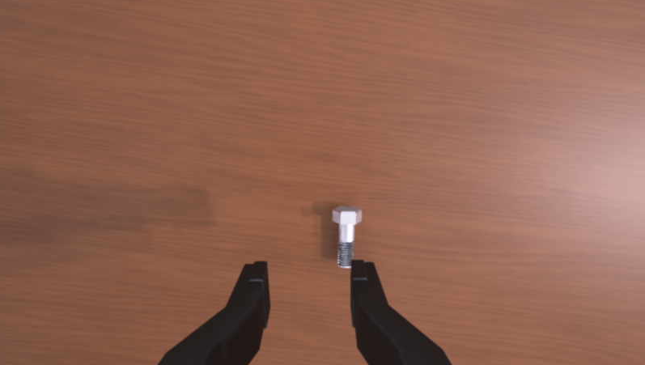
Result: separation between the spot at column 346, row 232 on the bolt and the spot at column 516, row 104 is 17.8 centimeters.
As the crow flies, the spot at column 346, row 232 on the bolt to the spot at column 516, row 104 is 17.8 centimeters.
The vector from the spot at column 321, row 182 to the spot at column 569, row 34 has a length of 23.6 centimeters.
